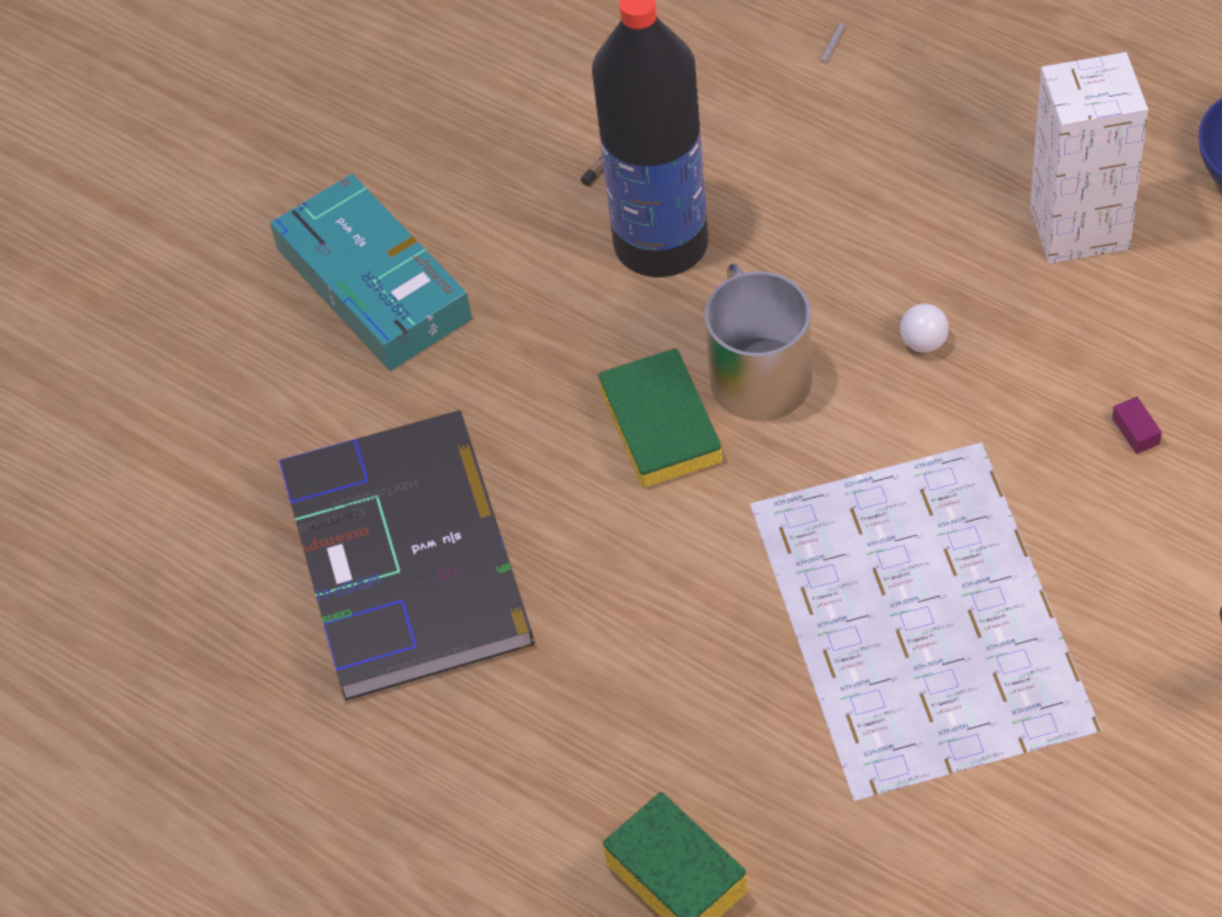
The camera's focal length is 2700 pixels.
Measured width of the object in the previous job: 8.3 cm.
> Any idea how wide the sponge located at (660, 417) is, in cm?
8
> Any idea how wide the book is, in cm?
16
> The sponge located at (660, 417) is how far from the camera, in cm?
233
